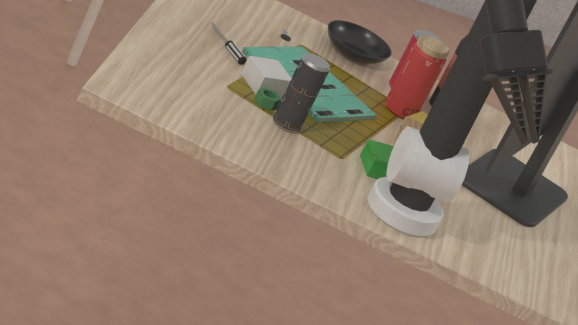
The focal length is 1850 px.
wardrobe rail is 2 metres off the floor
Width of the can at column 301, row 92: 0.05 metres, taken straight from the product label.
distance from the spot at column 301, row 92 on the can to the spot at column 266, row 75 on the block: 0.12 metres.
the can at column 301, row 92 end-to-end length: 0.14 metres.
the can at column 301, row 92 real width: 0.05 metres.
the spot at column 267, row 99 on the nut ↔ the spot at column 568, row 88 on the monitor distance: 0.52 metres.
